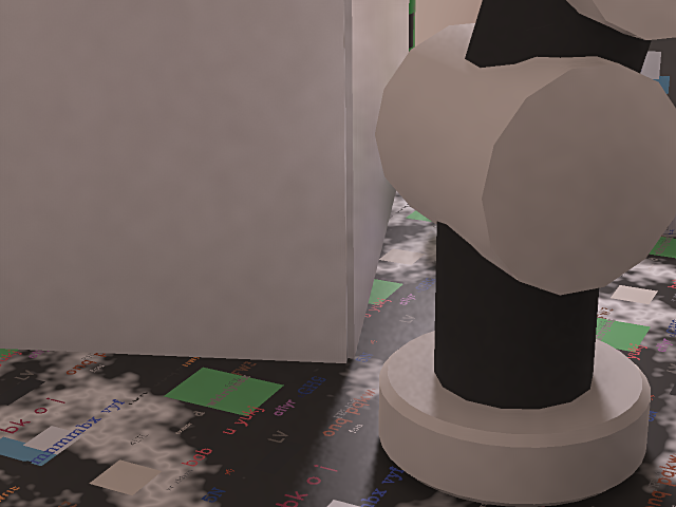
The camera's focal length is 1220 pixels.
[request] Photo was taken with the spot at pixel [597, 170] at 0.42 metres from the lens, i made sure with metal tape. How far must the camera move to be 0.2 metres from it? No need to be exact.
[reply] 0.22 metres
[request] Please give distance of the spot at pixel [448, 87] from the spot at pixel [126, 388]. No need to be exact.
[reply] about 0.21 metres
